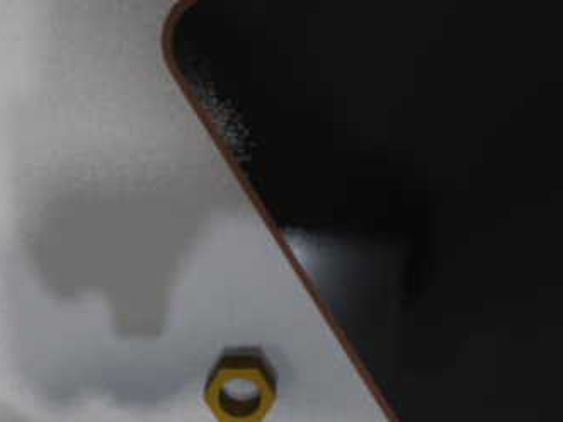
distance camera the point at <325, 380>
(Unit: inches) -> about 7.5in
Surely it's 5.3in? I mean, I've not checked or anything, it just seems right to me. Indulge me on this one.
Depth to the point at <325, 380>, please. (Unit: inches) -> about 7.5in
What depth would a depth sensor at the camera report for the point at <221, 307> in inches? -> about 7.3in
